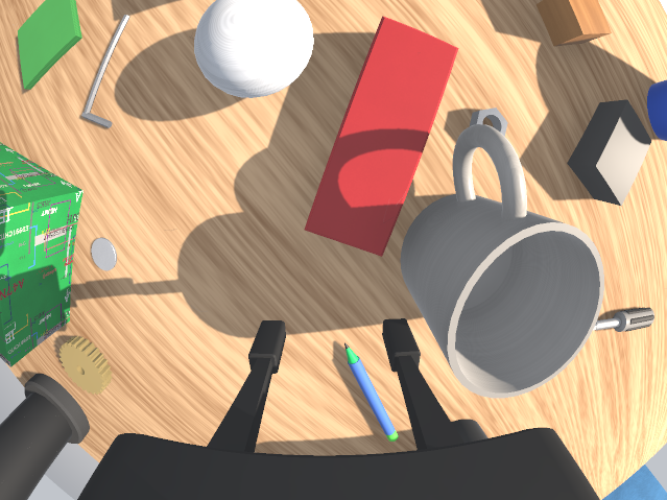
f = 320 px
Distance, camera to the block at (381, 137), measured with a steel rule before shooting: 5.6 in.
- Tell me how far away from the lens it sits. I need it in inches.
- 5.6 in
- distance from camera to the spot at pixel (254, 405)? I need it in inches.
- Roughly 2.9 in
